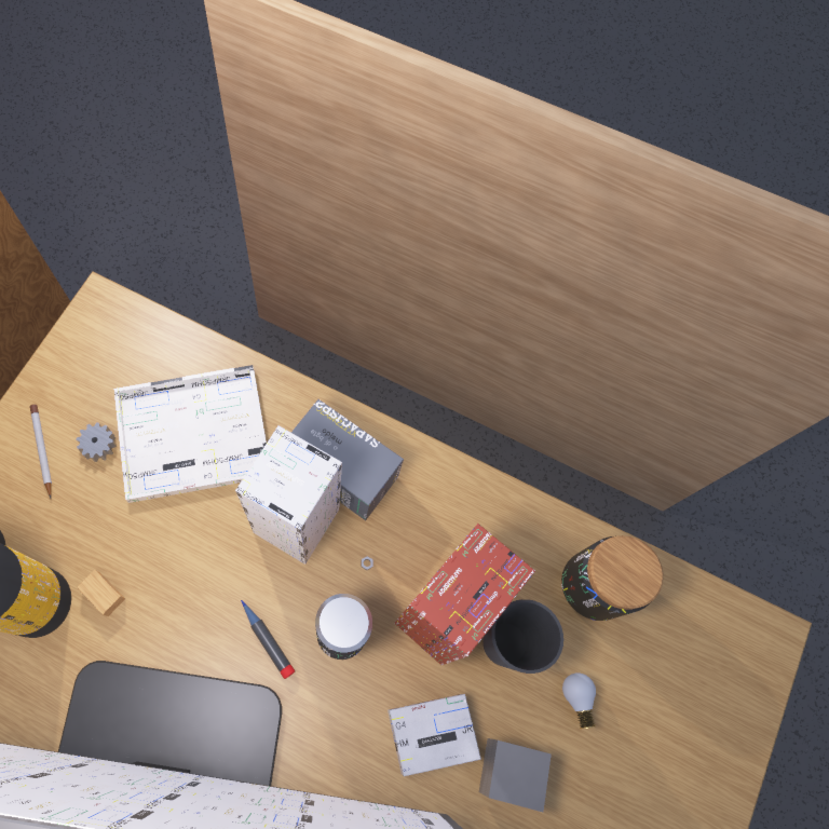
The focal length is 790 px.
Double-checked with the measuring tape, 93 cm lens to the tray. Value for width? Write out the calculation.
Distance from the camera ≈ 93.0 cm (given)
Edge pixels: (119, 446), (261, 421)
Size in the image = √((261 - 119)² + (446 - 421)²) = 144 px
True size = distance from the camera · size in the image / focal length = 93.0 · 144 / 790 = 17.0 cm
